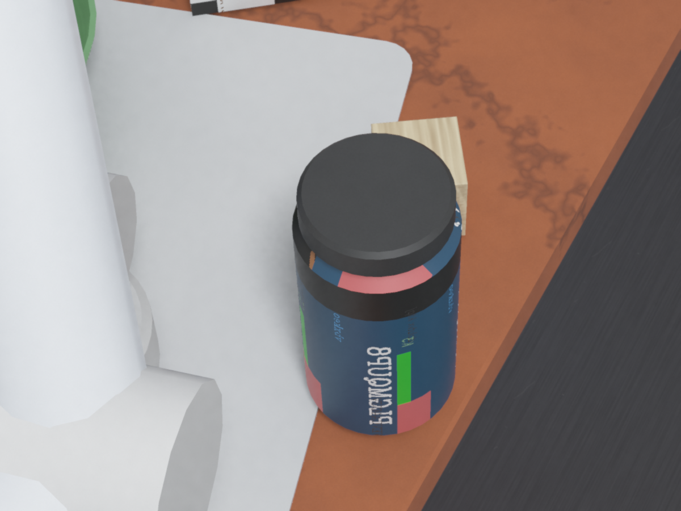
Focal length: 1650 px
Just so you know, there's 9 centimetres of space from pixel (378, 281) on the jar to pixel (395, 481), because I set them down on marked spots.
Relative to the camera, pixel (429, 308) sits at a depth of 48 centimetres.
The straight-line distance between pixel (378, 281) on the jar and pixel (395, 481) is 9 centimetres.
